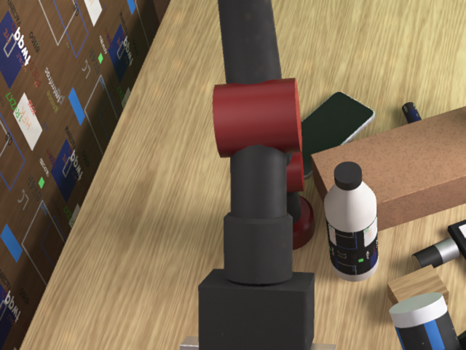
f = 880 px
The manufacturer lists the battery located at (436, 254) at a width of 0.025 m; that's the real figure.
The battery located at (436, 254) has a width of 0.025 m.
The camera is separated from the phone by 1.222 m.
